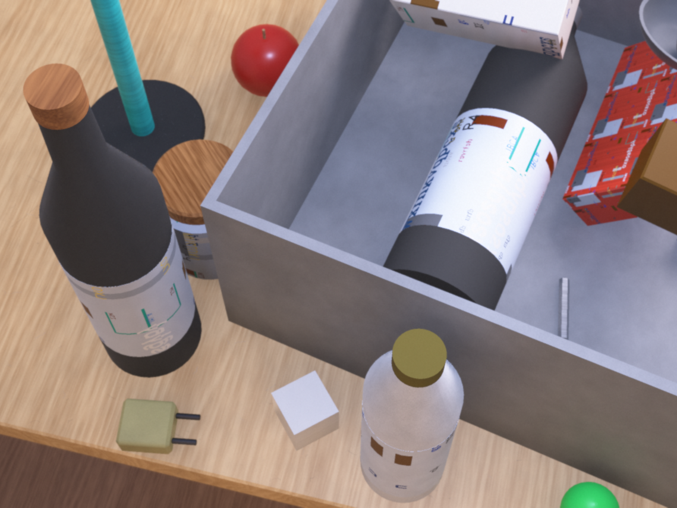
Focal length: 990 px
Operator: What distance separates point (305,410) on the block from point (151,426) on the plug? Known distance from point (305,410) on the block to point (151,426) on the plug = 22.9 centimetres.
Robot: Straight line: 22.9 centimetres.
